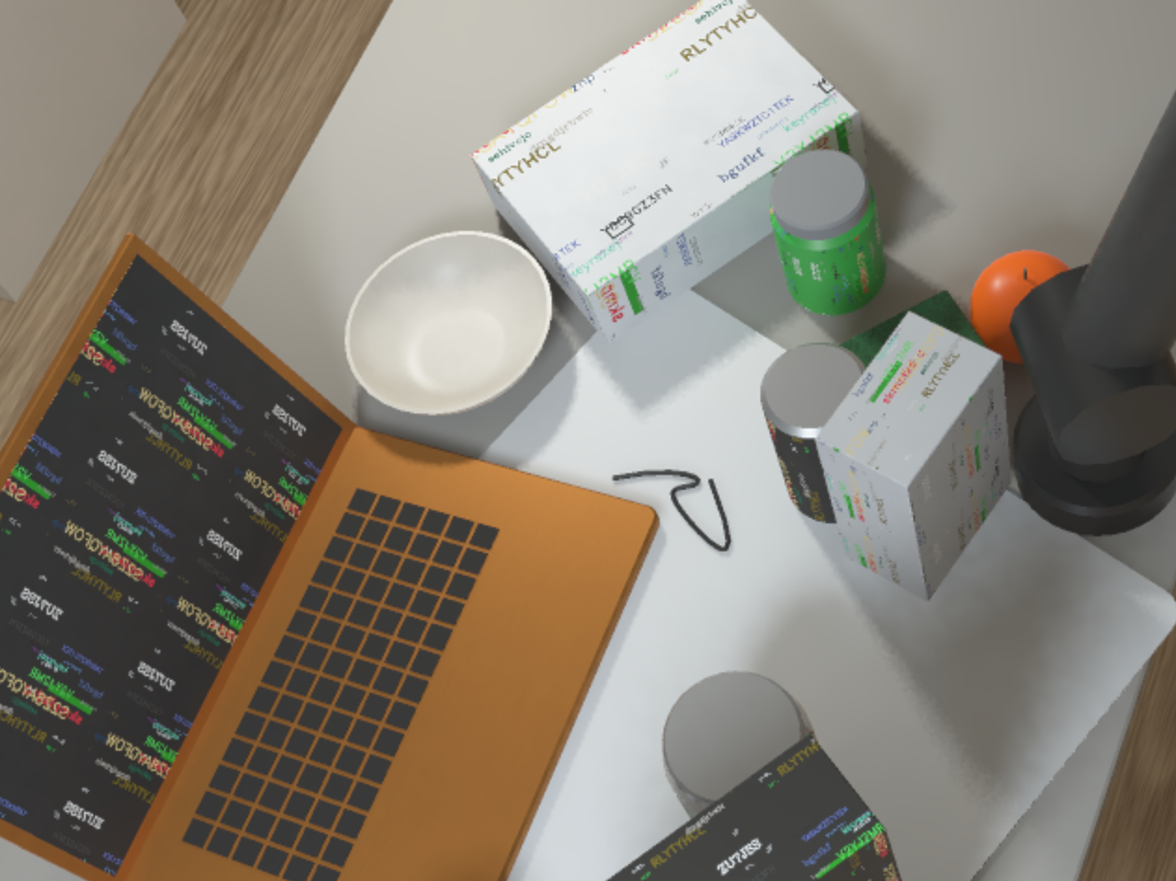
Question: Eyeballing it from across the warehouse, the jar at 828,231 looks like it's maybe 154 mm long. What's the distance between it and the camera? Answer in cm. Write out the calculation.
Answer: True size ≈ 11.3 cm
Edge pixels: (809, 153), (848, 312)
Size in pixels = √((848 − 809)² + (312 − 153)²) = 164 px
Focal length ≈ 1840 px
Distance from the camera = focal length × true size / size in pixels = 1840 × 11.3 / 164 = 126.8 cm
